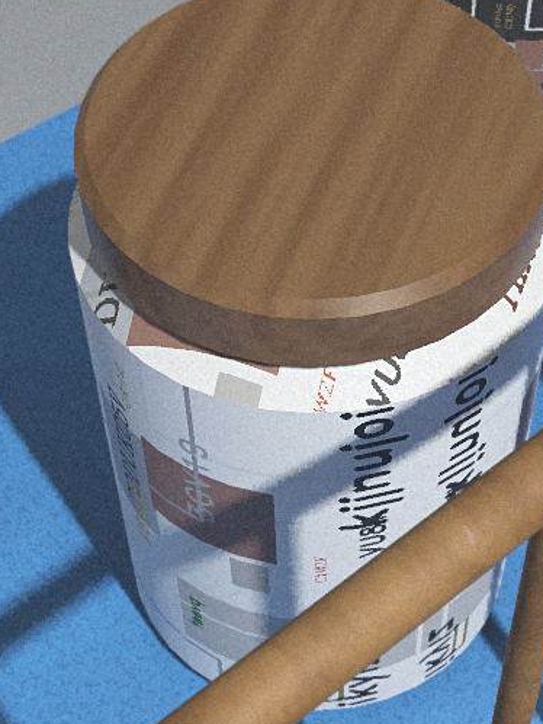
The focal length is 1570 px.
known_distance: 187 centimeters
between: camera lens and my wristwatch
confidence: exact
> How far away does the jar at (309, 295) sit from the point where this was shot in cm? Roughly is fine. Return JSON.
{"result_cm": 23}
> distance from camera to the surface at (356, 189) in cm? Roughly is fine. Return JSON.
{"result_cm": 24}
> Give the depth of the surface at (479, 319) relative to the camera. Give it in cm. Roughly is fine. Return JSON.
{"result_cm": 24}
